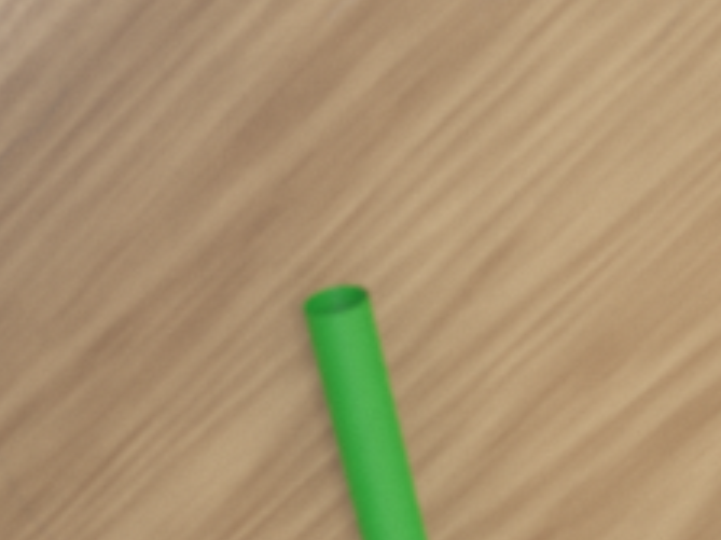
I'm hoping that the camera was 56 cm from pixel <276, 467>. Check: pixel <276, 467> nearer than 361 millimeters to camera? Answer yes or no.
Yes
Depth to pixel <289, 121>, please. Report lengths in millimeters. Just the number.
148
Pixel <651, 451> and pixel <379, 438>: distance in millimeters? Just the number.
29
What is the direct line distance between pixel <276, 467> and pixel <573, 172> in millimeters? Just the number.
40
